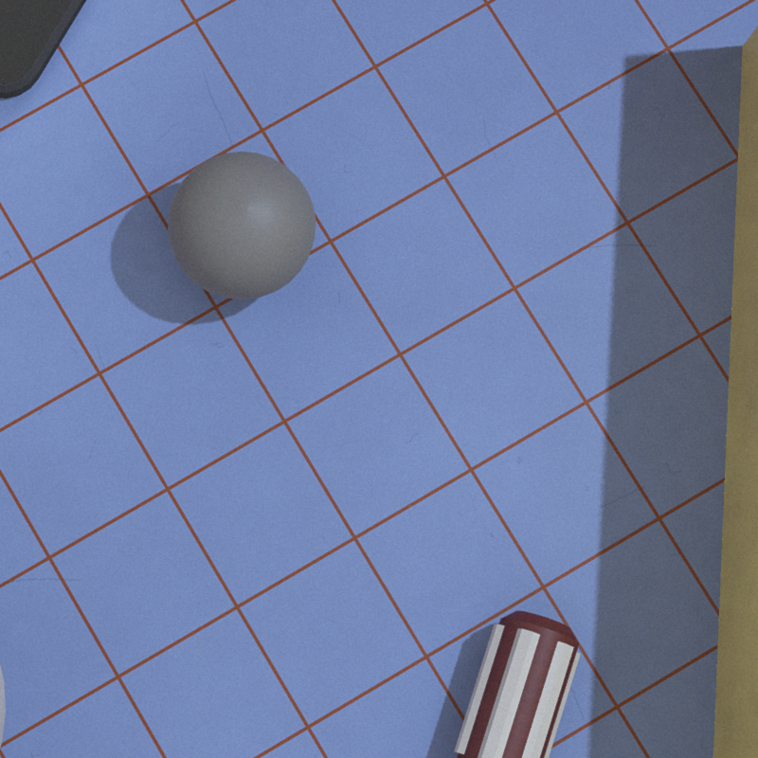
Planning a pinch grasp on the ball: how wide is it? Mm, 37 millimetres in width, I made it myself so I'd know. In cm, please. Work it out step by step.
Real size = 3.7 cm (given)
No estimate is needed, so the answer is 3.7 cm.
